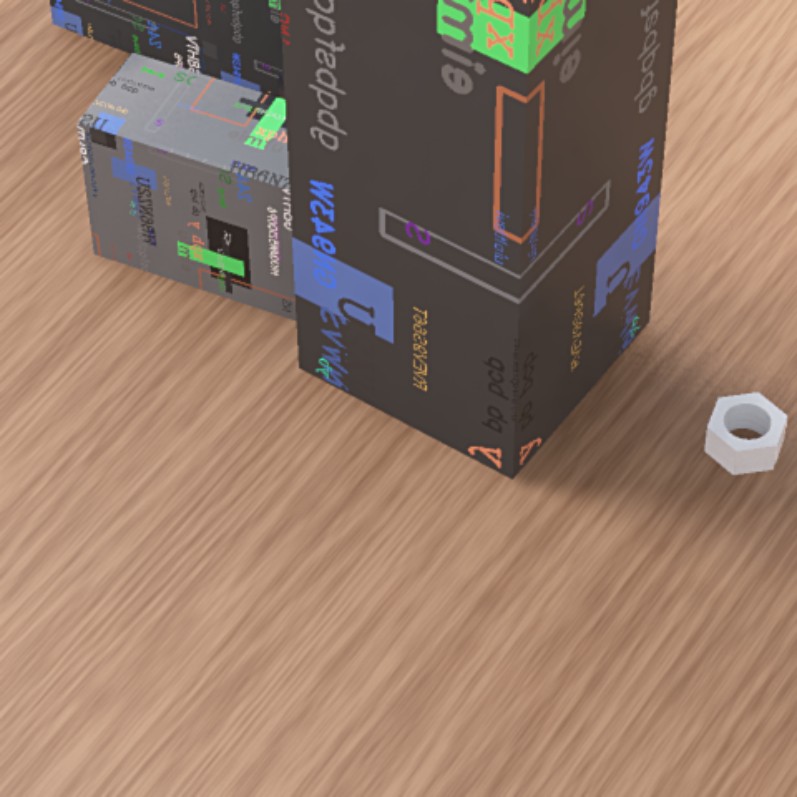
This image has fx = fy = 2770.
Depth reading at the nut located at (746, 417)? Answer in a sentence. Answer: Seen from the camera, the nut located at (746, 417) lies at a depth of 75.1 centimeters.
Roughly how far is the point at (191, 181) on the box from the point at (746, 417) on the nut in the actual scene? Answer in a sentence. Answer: The point at (191, 181) on the box and the point at (746, 417) on the nut are 16.3 centimeters apart.
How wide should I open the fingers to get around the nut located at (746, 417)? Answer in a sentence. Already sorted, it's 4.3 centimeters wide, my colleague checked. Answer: The width across the nut located at (746, 417) works out to 4.3 centimeters.
